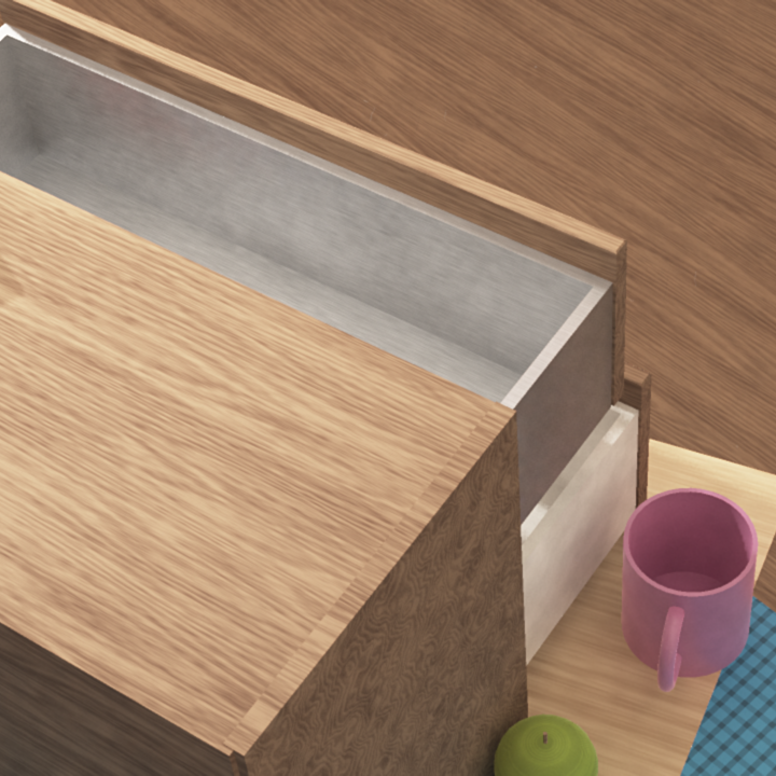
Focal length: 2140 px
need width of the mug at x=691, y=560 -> 0.08 m.
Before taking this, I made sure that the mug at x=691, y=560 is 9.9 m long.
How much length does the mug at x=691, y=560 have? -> Roughly 0.12 m. The 9.9 m figure must have the wrong number or unit.
